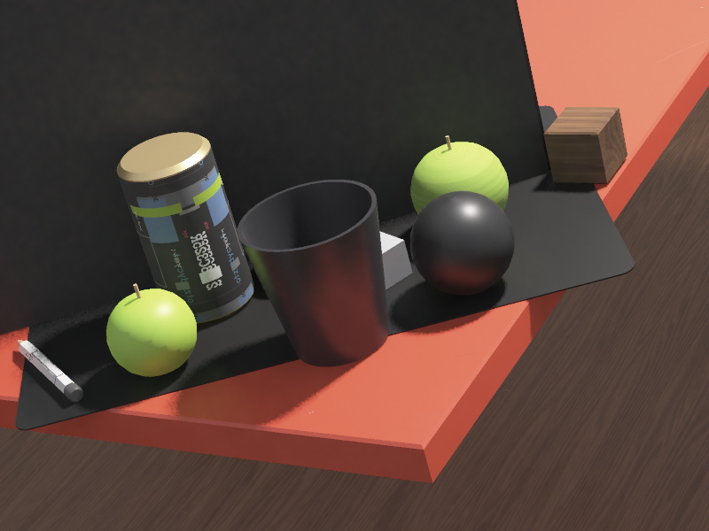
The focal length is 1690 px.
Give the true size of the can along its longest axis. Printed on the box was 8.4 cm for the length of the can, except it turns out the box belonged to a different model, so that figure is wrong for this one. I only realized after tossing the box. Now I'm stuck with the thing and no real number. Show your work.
Distance ≈ 116.9 cm
Edges: (156, 137), (217, 320)
Apparent span = sqrt((217 - 156)^2 + (320 - 137)^2) = 193 px
Physical span = distance * apparent span / focal length = 116.9 * 193 / 1690 = 13.4 cm
